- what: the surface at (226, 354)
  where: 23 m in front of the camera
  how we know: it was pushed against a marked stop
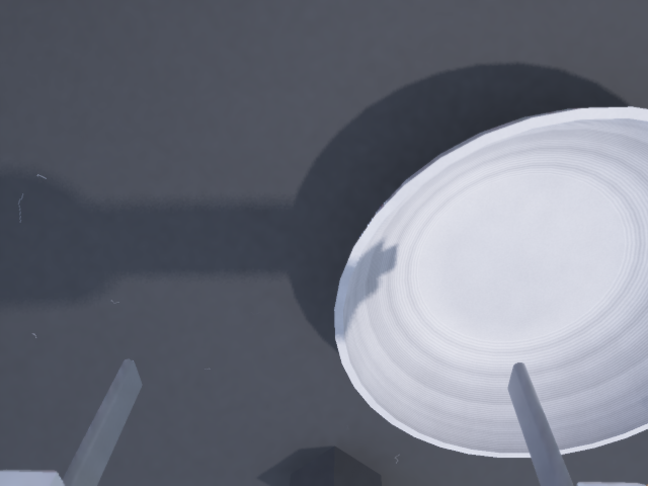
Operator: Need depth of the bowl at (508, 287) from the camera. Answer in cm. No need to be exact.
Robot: It's 20 centimeters away.
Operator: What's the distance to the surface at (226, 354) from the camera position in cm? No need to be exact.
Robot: I think there's been a mix-up: it looks like 23 centimeters, not 23 m.
